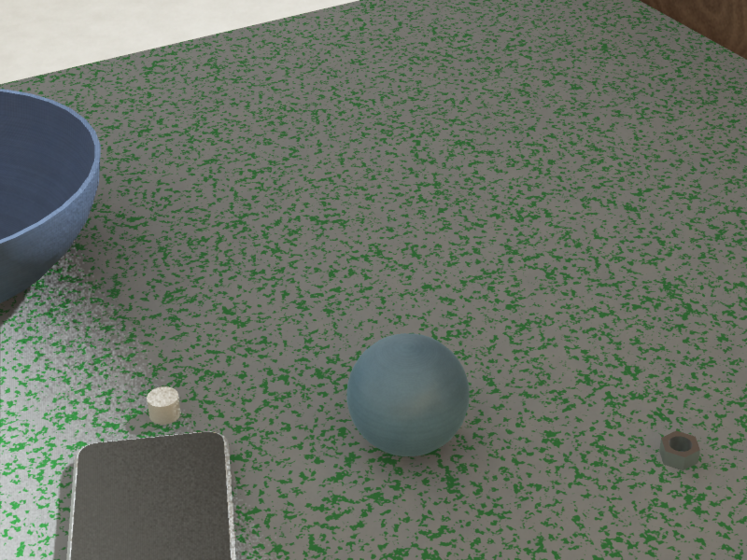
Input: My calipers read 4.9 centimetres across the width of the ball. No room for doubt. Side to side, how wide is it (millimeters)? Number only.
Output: 49
